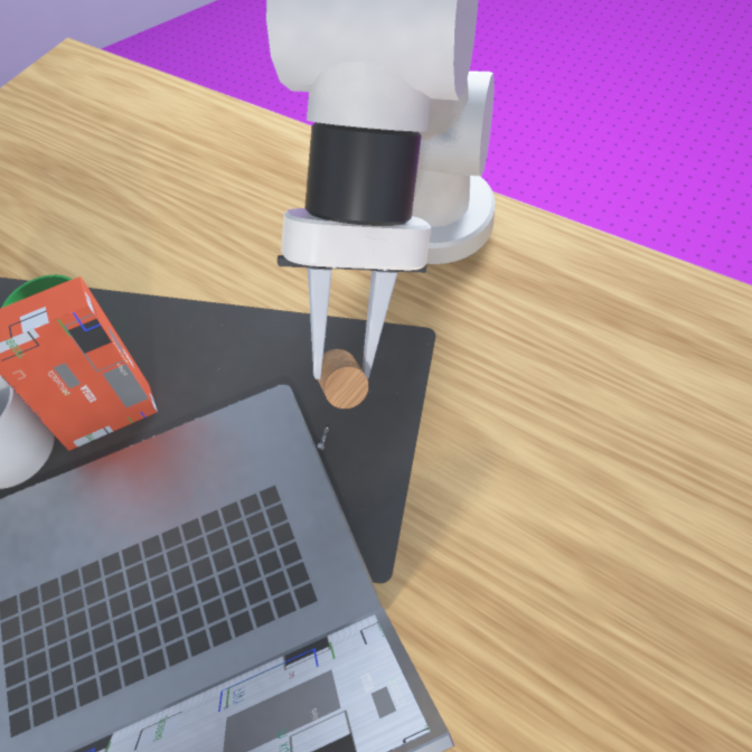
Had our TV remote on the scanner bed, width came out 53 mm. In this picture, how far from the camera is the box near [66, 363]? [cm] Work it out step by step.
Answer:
Real size ≈ 10.3 cm
Endpoints: (19, 394), (116, 334)
Apparent size = √((116 - 19)² + (394 - 334)²) = 114 px
Focal length ≈ 750 px
Depth = focal length × real size / apparent size = 750 × 10.3 / 114 = 67.8 cm
